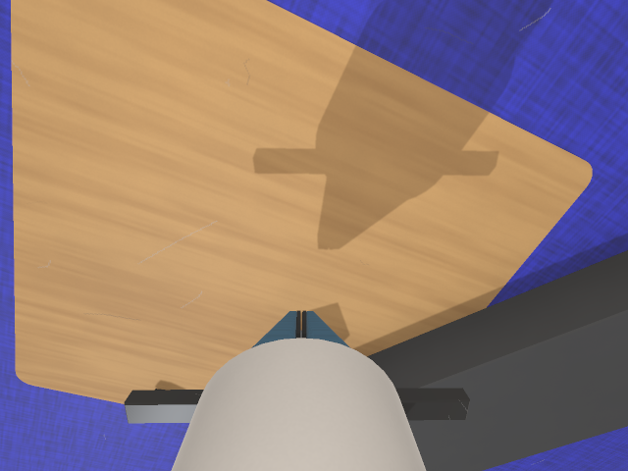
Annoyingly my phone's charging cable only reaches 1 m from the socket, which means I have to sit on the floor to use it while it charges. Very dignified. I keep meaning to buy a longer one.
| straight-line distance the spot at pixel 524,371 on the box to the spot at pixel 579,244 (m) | 0.077 |
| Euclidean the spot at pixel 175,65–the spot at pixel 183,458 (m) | 0.135 |
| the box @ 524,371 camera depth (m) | 0.17 |
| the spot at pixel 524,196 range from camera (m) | 0.161 |
